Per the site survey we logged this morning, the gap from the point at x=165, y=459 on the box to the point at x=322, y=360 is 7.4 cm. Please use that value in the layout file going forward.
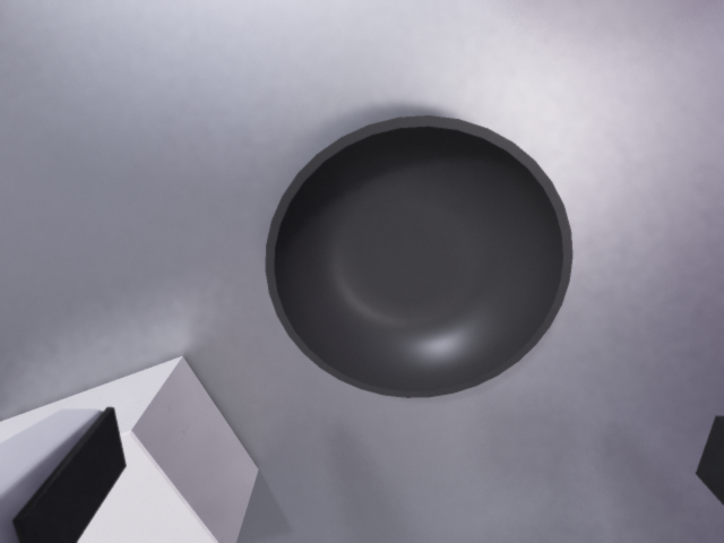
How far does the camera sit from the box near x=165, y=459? 18.2 cm
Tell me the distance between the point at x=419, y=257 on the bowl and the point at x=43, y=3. 16.3 cm
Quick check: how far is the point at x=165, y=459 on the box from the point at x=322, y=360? 7.4 cm
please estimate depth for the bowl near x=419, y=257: 18.8 cm
